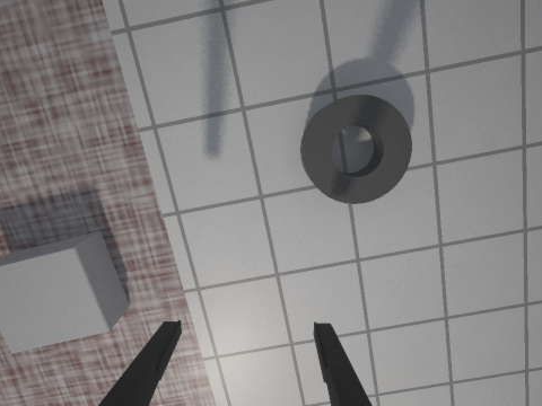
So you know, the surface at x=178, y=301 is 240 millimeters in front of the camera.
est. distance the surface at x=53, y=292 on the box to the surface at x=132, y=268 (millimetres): 49
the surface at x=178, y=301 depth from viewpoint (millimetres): 240
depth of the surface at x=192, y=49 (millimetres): 200
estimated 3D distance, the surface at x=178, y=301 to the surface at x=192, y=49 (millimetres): 177
